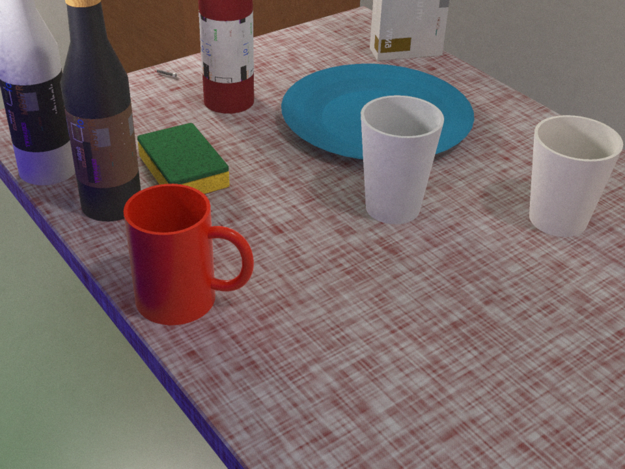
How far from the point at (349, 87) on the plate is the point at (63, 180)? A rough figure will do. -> 0.36 metres
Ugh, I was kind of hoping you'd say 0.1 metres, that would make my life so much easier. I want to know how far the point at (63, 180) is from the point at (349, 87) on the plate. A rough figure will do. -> 0.36 metres
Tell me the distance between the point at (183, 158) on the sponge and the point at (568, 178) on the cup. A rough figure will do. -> 0.38 metres
